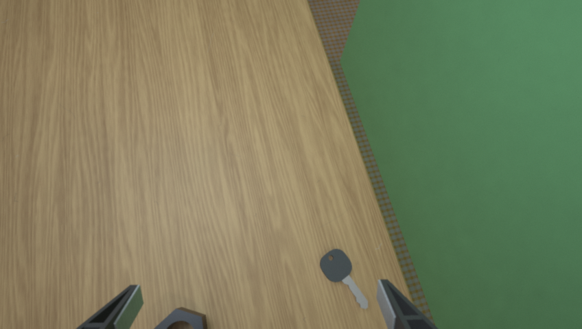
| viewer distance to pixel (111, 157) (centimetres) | 26.7 |
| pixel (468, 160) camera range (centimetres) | 63.7 |
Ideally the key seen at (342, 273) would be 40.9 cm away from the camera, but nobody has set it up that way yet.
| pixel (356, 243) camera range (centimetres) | 25.7 |
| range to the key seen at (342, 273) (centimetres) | 24.5 |
